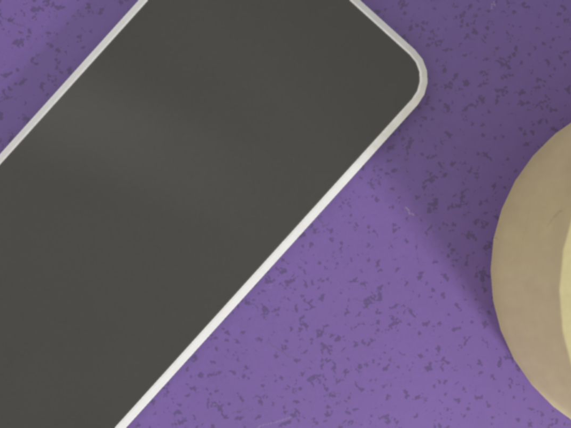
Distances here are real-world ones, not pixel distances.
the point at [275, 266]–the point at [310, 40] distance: 0.057 m.
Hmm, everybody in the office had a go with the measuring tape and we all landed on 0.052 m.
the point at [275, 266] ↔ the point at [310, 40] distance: 0.052 m.
